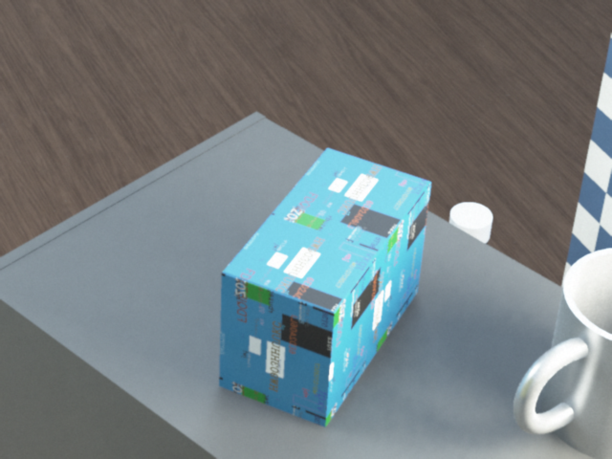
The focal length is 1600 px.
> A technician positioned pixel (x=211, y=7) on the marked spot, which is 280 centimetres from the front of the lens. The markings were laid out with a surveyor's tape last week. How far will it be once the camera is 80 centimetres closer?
200 centimetres.
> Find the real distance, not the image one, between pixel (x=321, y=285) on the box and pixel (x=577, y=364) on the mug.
12 centimetres.
